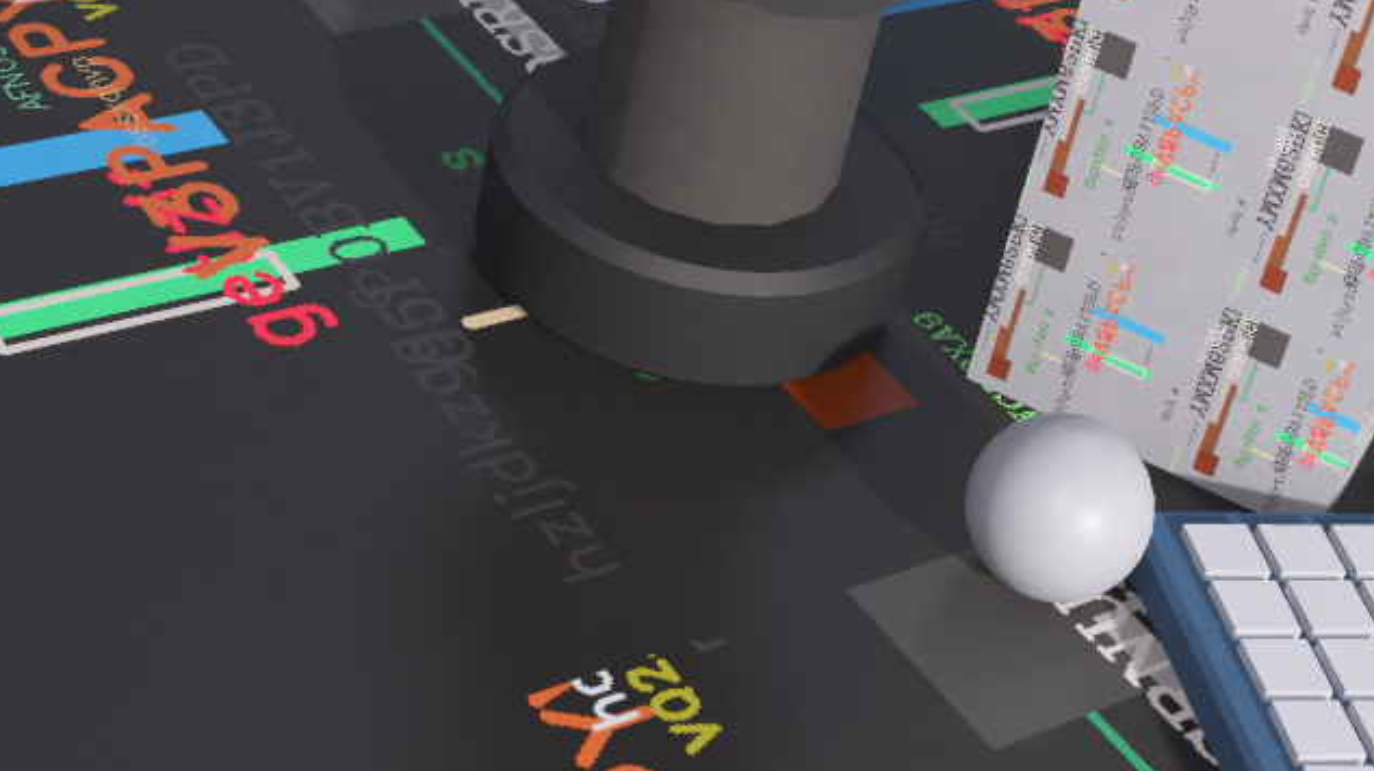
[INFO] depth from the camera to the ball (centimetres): 64.6
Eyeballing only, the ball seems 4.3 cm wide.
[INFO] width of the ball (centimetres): 4.2
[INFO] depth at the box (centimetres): 66.8
